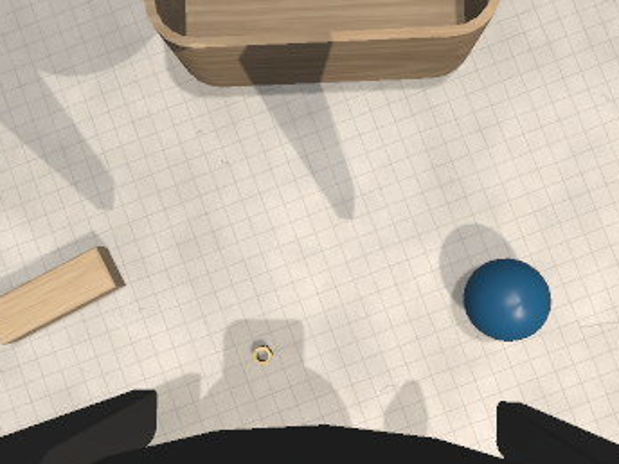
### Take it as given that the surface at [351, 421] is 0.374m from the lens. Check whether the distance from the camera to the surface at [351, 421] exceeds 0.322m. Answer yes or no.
Yes

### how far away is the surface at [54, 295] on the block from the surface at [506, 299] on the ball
It comes to 0.325m.

